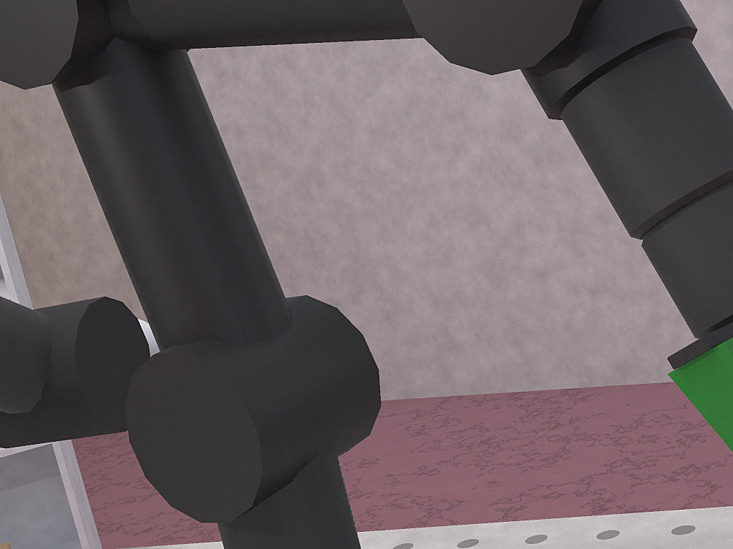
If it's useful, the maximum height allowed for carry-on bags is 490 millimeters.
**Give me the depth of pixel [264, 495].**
Approx. 790 millimeters.

